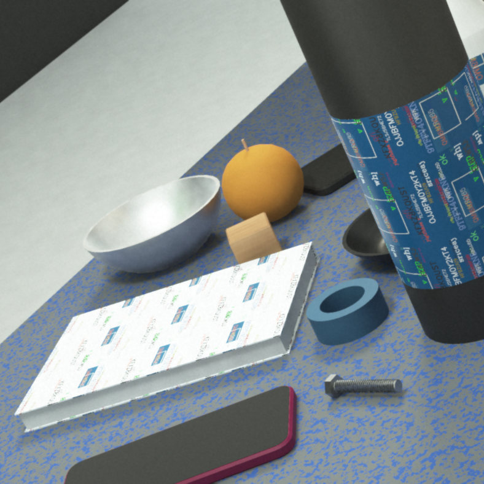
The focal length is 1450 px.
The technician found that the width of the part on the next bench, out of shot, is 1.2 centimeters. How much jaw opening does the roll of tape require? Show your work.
Depth ≈ 94.0 cm
Edge pixels: (312, 327), (382, 295)
Size in the image = sqrt((382 - 312)^2 + (327 - 295)^2) = 77 px
Physical size = depth * size in the image / focal length = 94.0 * 77 / 1450 = 5.0 cm
